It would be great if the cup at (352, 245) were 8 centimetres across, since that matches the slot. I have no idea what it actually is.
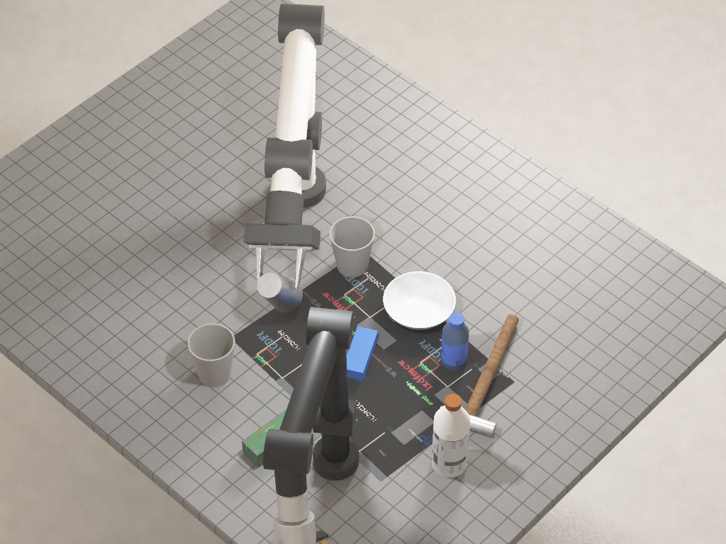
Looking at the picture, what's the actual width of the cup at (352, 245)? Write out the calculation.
Depth: about 365.2 cm
Edges: (332, 246), (371, 246)
Span in pixels = 371 - 332 = 39 px
Focal length: about 1830 px
Real span = depth * span in pixels / focal length = 365.2 * 39 / 1830 = 7.8 cm
